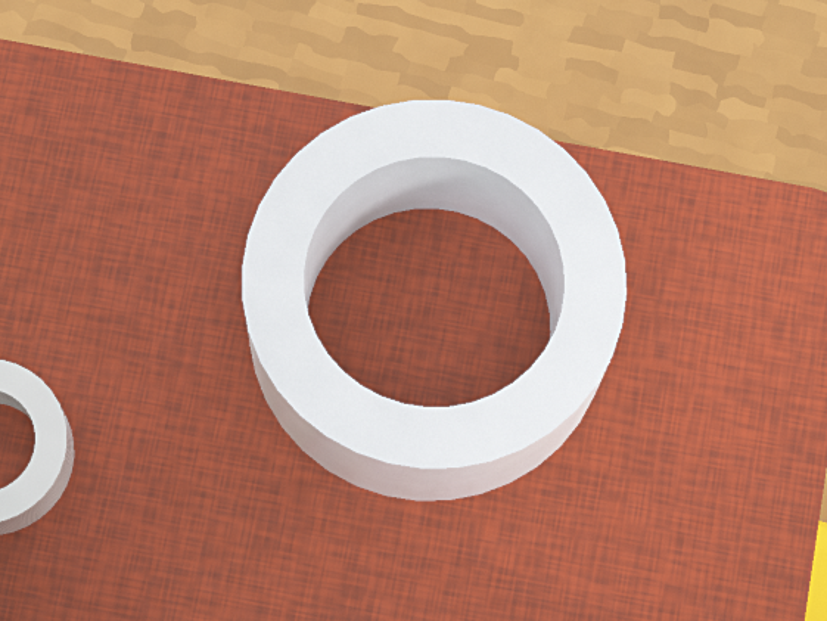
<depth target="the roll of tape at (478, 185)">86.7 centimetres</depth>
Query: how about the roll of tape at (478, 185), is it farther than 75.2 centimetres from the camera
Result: yes
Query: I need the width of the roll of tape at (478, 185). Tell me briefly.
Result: The width of the roll of tape at (478, 185) is 14.1 centimetres.
